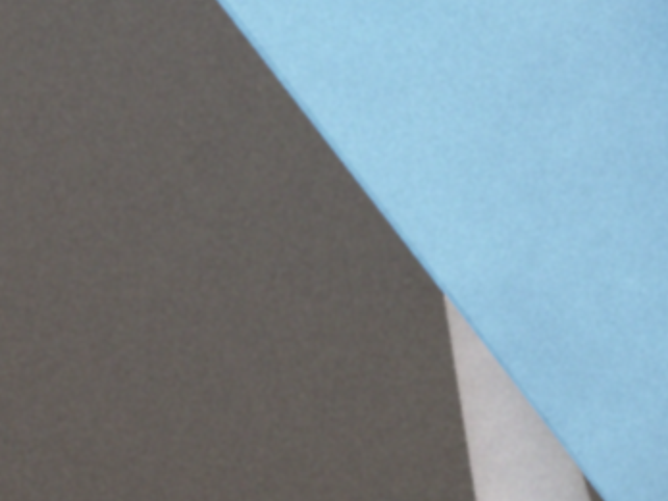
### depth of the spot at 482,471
25.3 in.

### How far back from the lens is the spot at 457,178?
7.3 in.

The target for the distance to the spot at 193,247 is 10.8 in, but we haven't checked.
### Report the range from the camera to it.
35.9 in.

